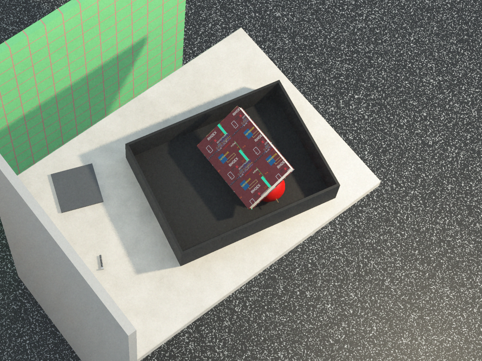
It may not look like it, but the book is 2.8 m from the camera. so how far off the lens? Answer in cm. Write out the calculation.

Distance ≈ 280.0 cm (from the question)
Answer: 280.0 cm
